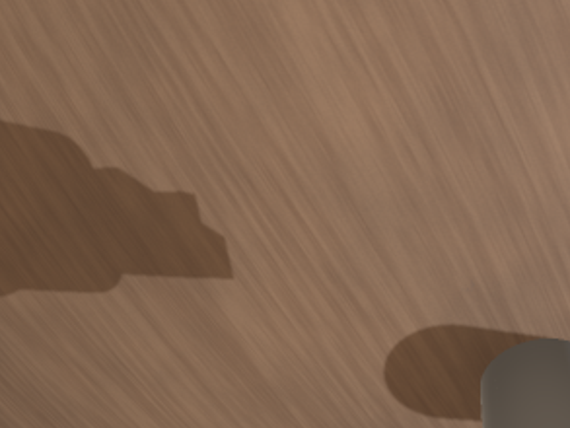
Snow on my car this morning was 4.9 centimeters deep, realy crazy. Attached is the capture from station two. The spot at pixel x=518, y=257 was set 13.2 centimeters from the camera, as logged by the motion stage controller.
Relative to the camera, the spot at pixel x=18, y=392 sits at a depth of 20.7 centimeters.
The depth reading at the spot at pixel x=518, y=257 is 13.2 centimeters.
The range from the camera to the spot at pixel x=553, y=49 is 10.7 centimeters.
